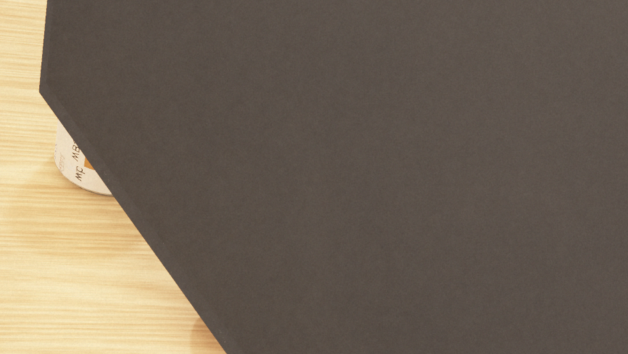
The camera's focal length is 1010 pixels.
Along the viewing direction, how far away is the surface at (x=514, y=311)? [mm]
263 millimeters
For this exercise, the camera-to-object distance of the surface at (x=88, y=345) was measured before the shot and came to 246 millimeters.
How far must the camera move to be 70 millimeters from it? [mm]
176 millimeters
